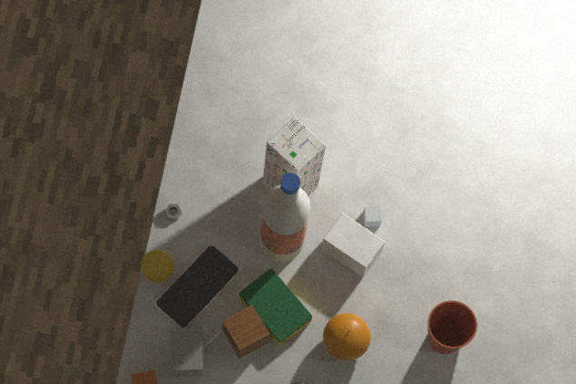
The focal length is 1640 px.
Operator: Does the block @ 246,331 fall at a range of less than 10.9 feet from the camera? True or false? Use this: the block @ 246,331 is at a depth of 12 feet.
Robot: false
